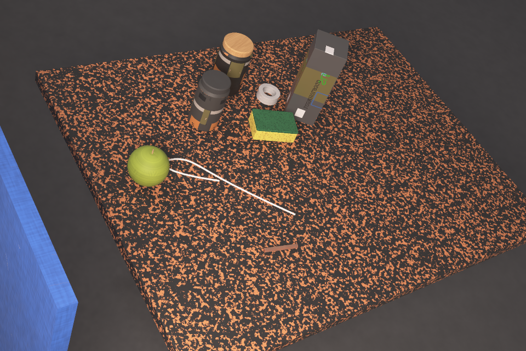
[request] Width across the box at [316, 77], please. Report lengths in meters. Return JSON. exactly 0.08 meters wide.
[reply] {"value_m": 0.08}
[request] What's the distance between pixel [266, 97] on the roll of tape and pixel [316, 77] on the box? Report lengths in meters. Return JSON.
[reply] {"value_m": 0.14}
